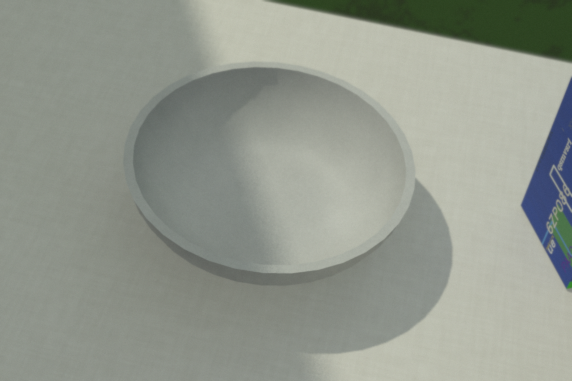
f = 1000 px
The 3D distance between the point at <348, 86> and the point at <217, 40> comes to 7.7 cm.
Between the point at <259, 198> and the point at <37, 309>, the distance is 8.2 cm.
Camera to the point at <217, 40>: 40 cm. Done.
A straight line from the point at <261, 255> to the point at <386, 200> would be 4.5 cm long.
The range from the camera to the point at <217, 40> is 40 cm.
